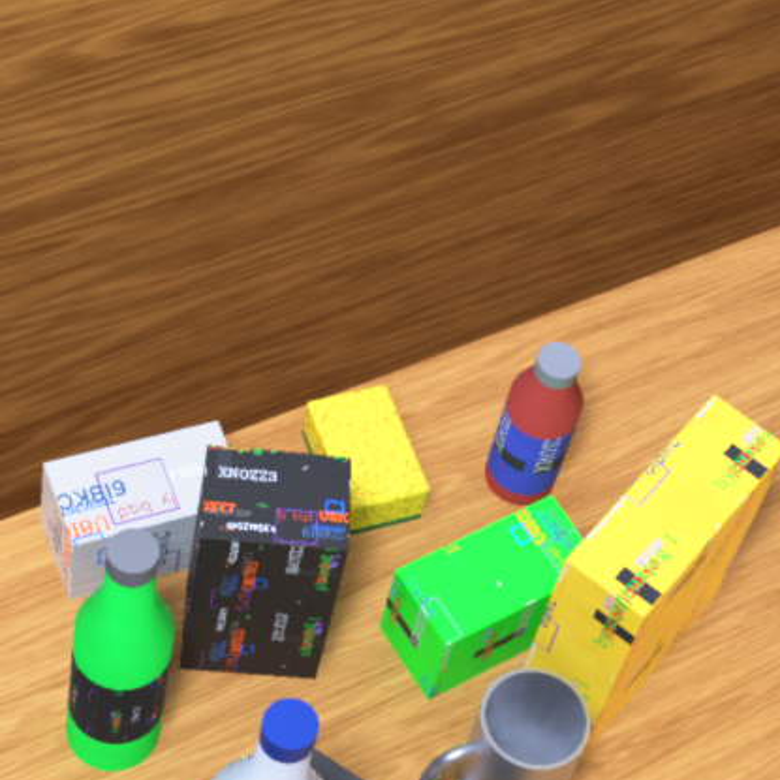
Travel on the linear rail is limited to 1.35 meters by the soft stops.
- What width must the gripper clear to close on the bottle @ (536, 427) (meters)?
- 0.05 meters.
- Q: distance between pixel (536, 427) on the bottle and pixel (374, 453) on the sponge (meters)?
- 0.12 meters.
